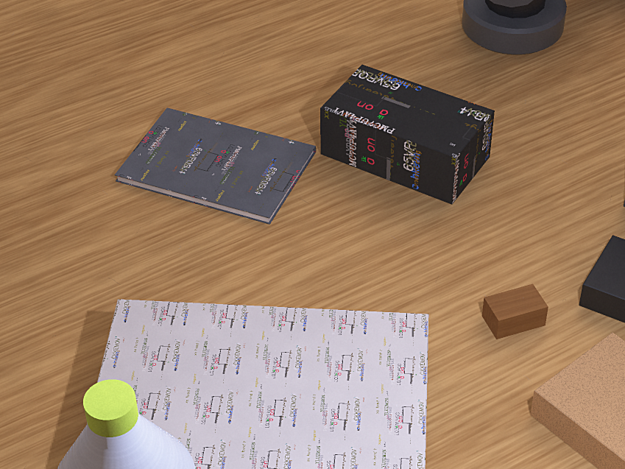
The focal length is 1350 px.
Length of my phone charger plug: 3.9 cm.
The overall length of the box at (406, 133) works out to 17 cm.
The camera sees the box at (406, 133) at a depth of 132 cm.
